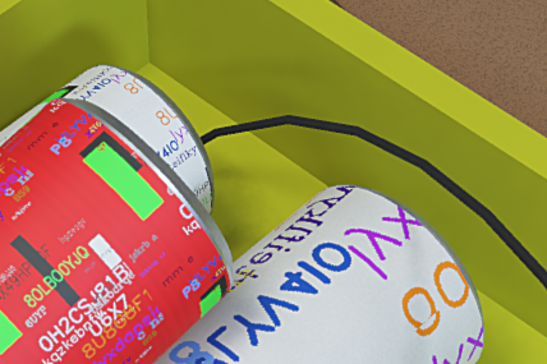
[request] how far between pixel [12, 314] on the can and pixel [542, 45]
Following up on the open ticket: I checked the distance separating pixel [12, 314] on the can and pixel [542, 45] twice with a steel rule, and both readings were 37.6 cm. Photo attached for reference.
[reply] 37.6 cm
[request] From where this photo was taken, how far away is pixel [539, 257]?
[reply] 79.7 cm
